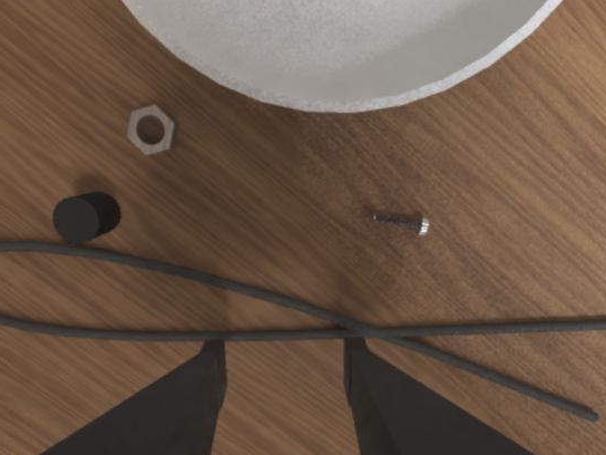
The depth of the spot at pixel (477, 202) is 17.4 cm.
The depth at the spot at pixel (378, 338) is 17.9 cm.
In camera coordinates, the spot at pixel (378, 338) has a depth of 17.9 cm.
